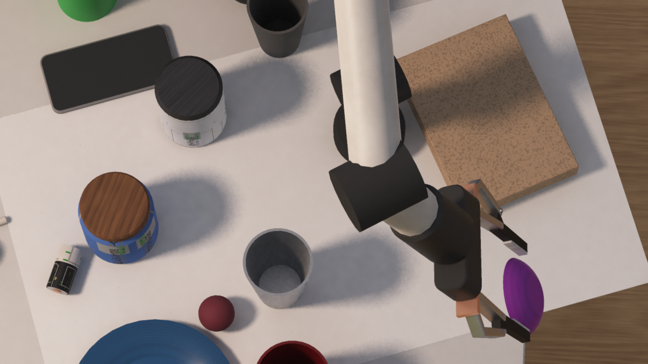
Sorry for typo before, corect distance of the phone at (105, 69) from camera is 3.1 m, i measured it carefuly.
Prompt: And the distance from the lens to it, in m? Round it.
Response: 3.1 m.

